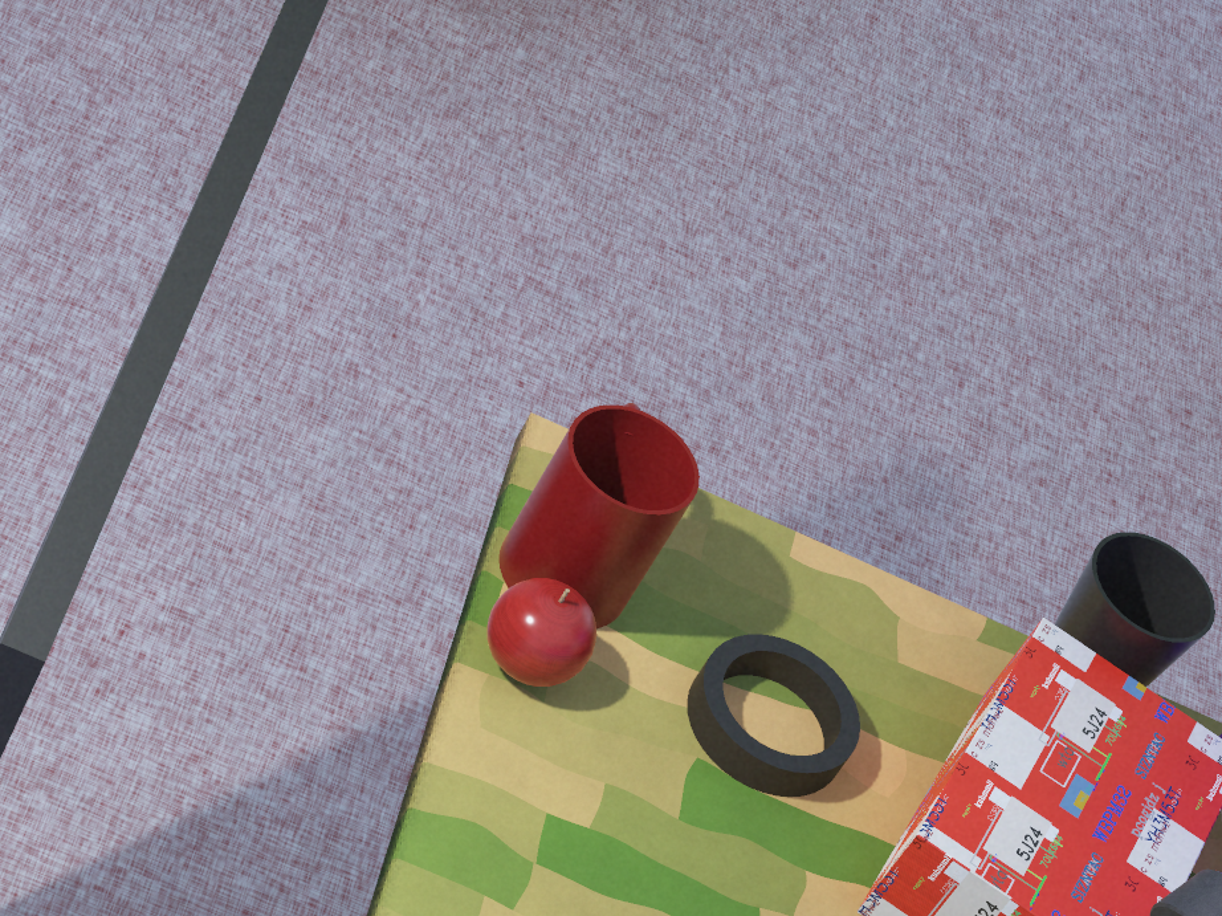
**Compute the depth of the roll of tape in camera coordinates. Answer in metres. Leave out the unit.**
2.06

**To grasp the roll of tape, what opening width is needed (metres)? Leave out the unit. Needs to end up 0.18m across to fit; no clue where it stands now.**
0.1

